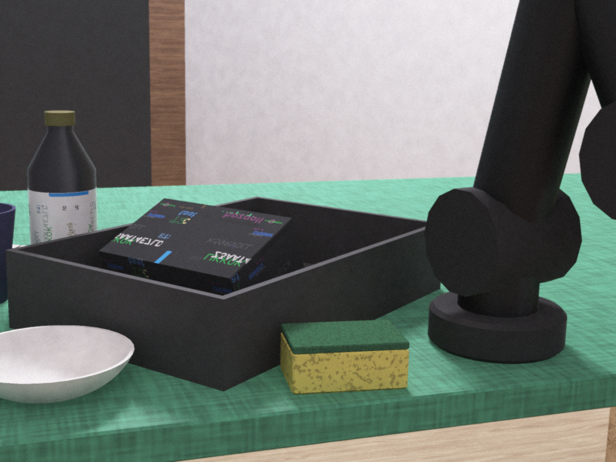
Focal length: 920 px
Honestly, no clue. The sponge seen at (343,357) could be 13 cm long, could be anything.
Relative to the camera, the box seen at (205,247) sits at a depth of 85 cm.
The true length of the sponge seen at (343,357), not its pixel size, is 10 cm.
